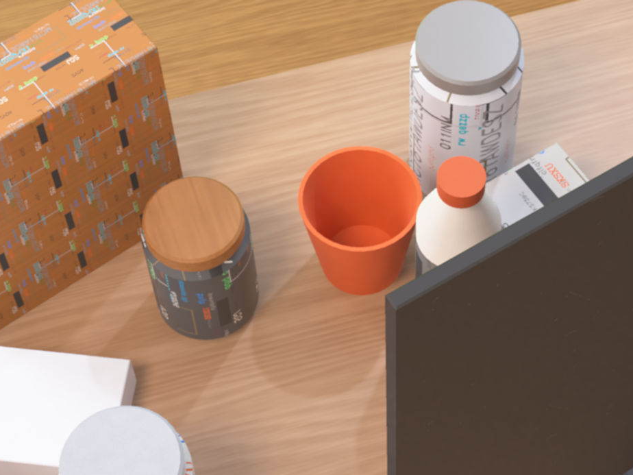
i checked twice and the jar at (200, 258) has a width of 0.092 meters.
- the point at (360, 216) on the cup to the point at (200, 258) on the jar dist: 0.217 meters
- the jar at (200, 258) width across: 0.092 meters
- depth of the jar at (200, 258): 1.451 meters
